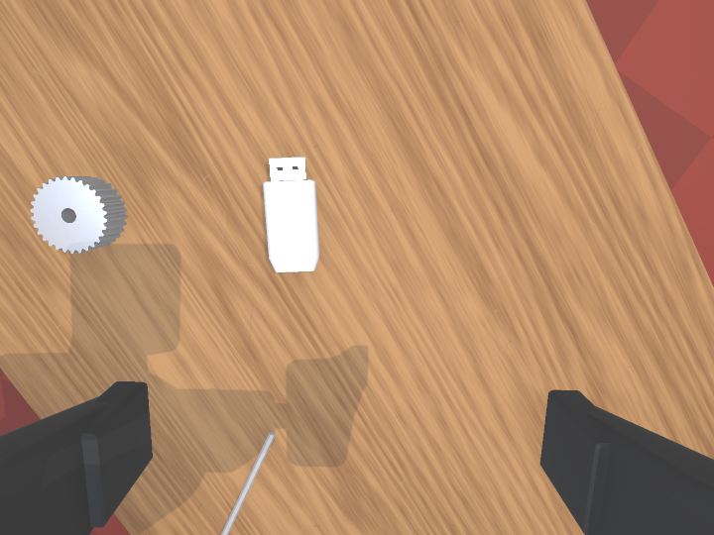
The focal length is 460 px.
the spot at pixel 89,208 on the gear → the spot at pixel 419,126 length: 13.1 cm.
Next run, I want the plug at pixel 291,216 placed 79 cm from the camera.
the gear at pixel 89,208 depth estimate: 17.5 cm.
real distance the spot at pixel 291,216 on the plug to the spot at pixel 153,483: 14.4 cm.
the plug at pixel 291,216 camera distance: 18.4 cm.
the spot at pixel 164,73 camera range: 18 cm.
